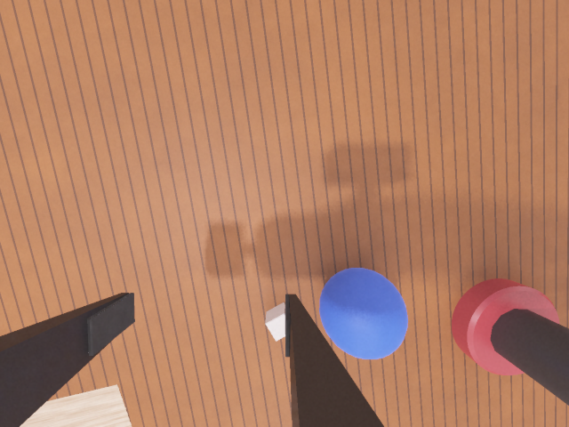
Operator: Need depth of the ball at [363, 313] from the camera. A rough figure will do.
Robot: 14 cm.
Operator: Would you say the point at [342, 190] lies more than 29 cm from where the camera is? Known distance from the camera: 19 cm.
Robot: No.
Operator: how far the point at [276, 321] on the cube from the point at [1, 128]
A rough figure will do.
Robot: 29 cm.
